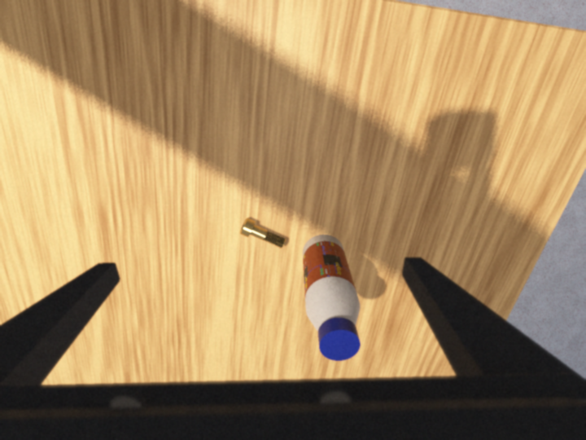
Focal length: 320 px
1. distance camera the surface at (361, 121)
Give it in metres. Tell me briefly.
Somewhere near 0.294m.
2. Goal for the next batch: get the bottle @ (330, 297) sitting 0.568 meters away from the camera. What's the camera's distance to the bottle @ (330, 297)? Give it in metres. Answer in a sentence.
It's about 0.251m away.
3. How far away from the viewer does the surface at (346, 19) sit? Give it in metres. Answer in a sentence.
I'd estimate 0.261m.
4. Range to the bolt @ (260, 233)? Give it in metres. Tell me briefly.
About 0.325m from the camera.
